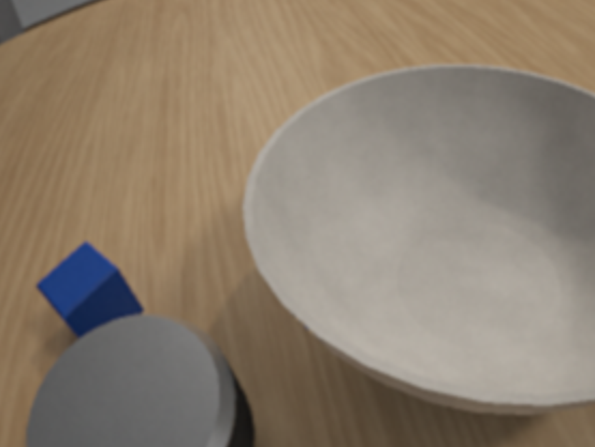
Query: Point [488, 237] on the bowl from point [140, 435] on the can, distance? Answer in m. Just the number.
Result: 0.17
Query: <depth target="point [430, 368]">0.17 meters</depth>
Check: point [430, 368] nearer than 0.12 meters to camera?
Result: no
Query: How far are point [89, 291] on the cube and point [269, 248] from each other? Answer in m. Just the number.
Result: 0.09
